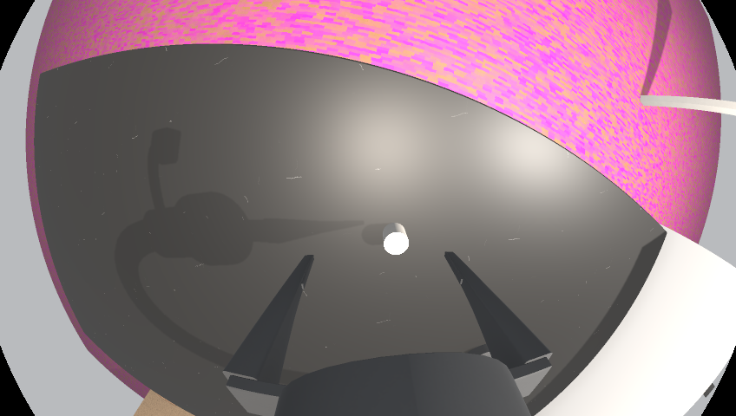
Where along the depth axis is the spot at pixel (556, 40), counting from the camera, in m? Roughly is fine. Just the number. 0.64
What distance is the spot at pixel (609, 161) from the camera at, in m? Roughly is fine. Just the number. 0.79
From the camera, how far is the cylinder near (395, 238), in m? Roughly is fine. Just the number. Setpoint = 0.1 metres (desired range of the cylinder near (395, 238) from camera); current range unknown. 0.23
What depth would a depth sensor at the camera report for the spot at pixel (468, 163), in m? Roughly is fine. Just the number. 0.23
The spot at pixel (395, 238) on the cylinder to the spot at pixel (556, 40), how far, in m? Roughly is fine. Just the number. 1.16
